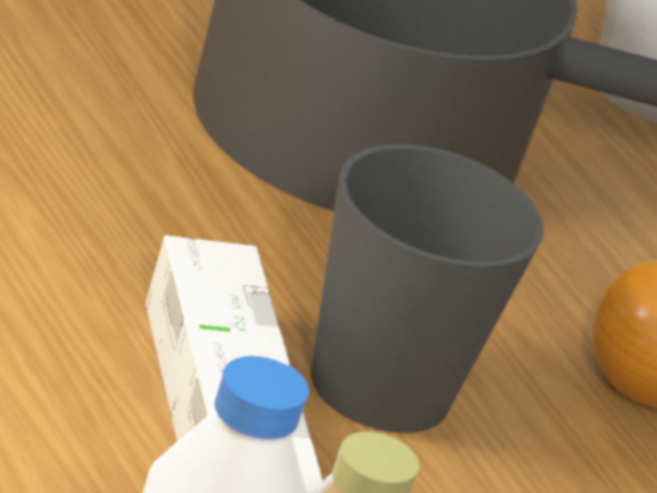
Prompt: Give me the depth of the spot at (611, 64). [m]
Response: 1.51m.

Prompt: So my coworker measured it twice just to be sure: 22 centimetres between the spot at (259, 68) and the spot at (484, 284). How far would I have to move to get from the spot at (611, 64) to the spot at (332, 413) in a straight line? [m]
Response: 0.24m.

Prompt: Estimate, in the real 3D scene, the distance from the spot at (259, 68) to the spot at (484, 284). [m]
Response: 0.22m.

